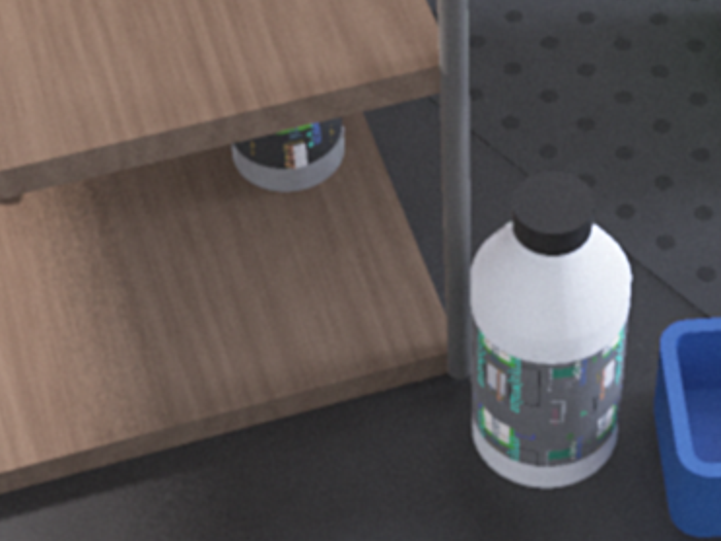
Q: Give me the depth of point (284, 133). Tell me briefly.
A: Looks like 90.8 cm.
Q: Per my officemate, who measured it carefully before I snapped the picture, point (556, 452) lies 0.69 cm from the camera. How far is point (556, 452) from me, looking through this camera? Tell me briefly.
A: It looks closer to 82.9 cm, so I'd double-check that 0.69 cm.
